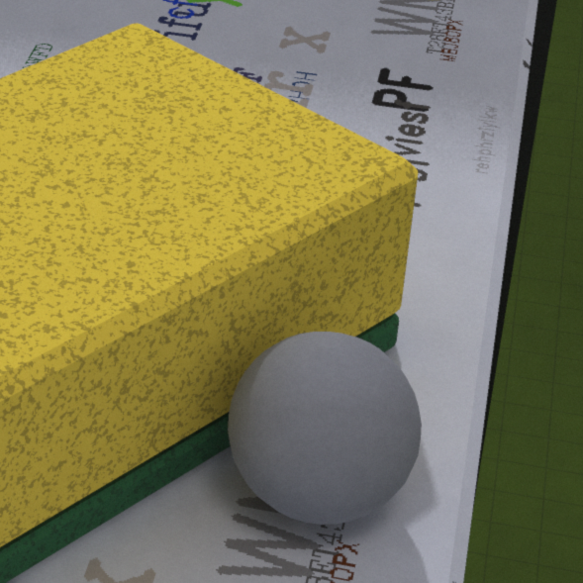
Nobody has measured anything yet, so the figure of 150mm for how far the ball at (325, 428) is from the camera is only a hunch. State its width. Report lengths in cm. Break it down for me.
Depth ~ 25.9 cm
Opposite edges: (240, 470), (409, 385)
Apparent size = sqrt((409 - 240)**2 + (470 - 385)**2) = 189 px
Focal length ~ 1900 px
True size = depth * apparent size / focal length = 25.9 * 189 / 1900 = 2.6 cm
